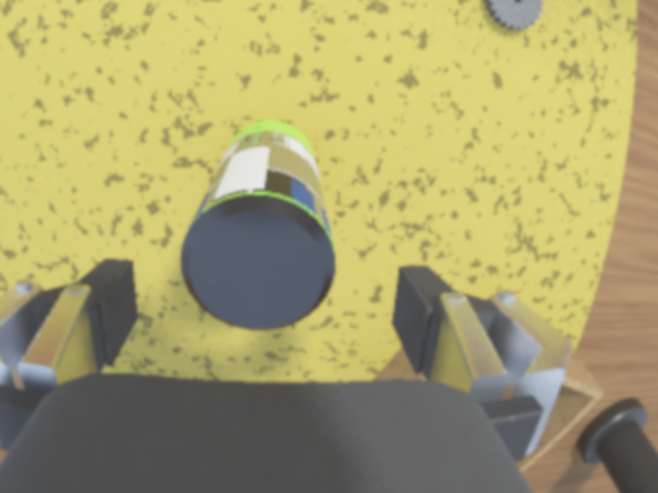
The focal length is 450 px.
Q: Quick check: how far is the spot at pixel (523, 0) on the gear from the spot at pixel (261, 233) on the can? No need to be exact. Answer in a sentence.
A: The straight-line distance between the spot at pixel (523, 0) on the gear and the spot at pixel (261, 233) on the can is 21 centimeters.
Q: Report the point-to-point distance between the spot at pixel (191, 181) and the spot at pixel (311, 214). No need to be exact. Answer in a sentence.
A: The 3D distance between the spot at pixel (191, 181) and the spot at pixel (311, 214) comes to 15 centimeters.
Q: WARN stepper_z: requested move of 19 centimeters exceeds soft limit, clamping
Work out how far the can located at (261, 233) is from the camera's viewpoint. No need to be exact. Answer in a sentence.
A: The camera is separated from the can located at (261, 233) by 14 centimeters.
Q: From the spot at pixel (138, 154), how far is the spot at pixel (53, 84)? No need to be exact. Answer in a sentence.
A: A straight line from the spot at pixel (138, 154) to the spot at pixel (53, 84) would be 7 centimeters long.
